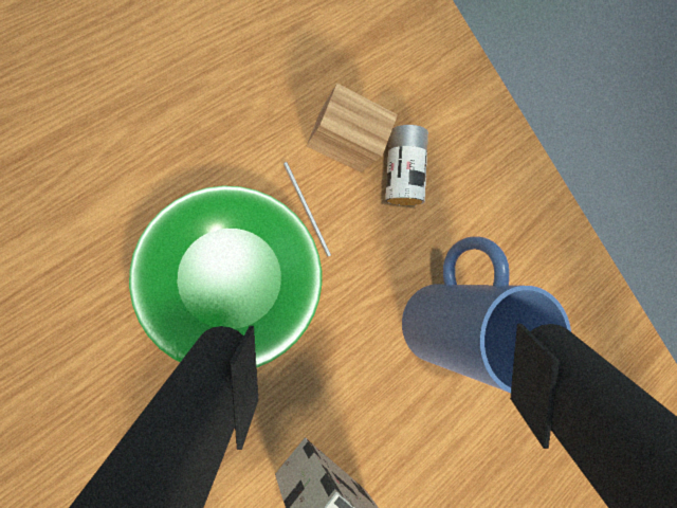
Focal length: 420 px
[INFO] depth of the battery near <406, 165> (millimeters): 346
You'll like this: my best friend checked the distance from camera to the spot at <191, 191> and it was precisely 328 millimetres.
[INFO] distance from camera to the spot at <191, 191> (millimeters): 328
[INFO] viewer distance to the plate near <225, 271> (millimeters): 327
